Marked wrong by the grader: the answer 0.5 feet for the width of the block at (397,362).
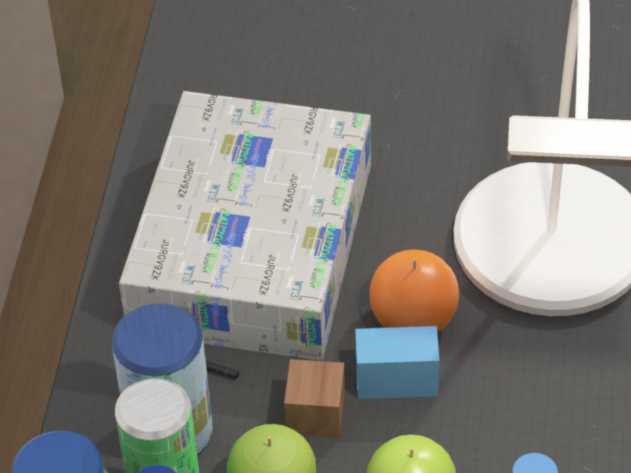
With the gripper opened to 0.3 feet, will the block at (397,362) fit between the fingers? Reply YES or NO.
YES

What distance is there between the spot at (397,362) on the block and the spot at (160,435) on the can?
It's about 0.7 feet.

